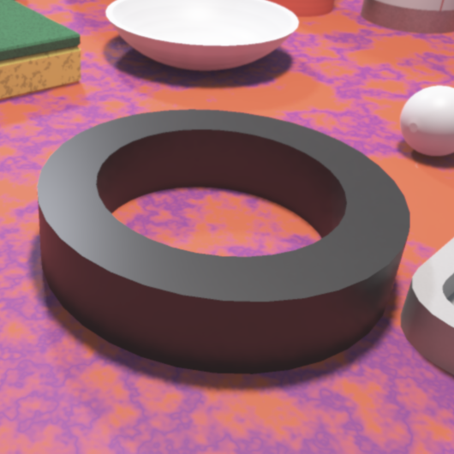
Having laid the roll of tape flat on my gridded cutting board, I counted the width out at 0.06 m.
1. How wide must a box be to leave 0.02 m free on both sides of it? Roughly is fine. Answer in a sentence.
That would be 0.1 m.
